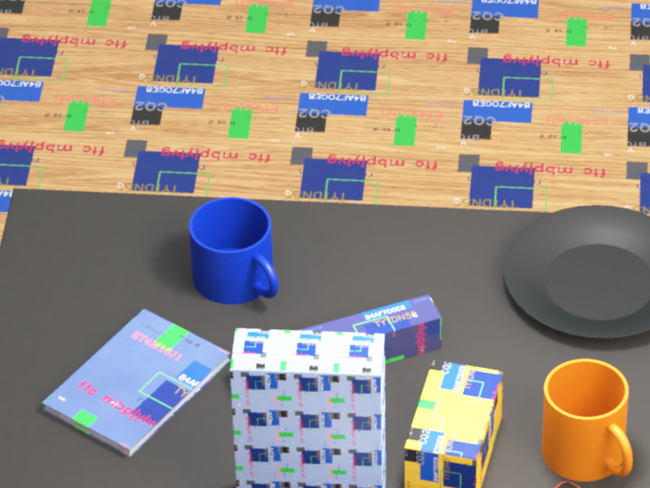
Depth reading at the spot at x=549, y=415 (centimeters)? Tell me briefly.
Roughly 325 centimetres.
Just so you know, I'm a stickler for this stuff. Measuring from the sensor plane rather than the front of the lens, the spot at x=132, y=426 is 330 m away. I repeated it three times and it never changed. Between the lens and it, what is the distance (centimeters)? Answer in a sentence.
About 334 centimetres, going by the photo. Is 330 m a typo?
